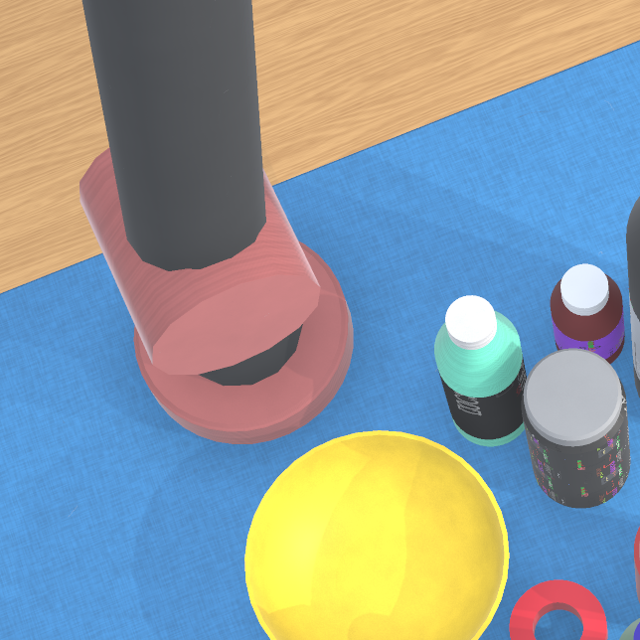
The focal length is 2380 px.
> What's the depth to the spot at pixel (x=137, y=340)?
I'd say 1.59 meters.
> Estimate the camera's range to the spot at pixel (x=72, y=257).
Depth: 2.69 meters.
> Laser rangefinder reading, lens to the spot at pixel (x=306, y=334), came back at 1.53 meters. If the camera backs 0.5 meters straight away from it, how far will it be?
Going by the figure you gave, it's 2.03 meters.
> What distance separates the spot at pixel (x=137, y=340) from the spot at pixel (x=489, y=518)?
I get 0.26 meters.
